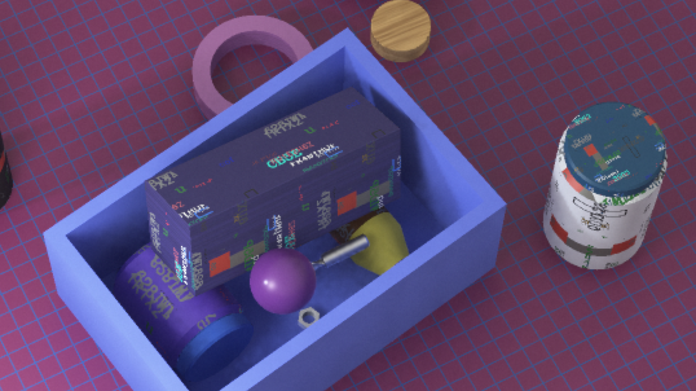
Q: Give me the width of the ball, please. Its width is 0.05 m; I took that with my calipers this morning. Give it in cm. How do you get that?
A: Real span = 5.0 cm (given)
Answer: 5.0 cm
